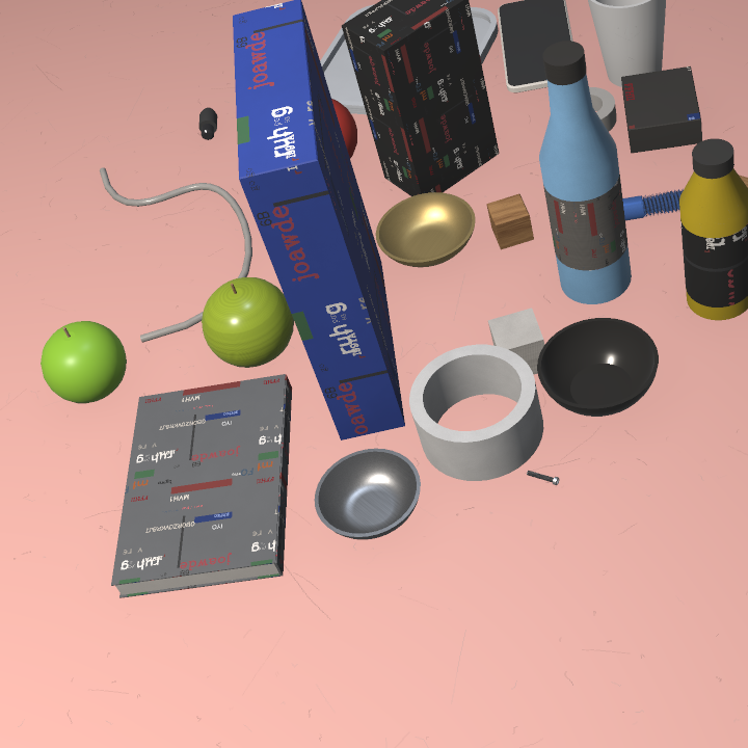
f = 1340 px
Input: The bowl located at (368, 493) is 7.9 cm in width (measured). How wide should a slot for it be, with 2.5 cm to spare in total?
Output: 10.4 cm
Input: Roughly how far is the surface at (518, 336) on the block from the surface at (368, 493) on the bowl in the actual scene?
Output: about 17.3 cm
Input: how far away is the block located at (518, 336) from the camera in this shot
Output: about 105.8 cm
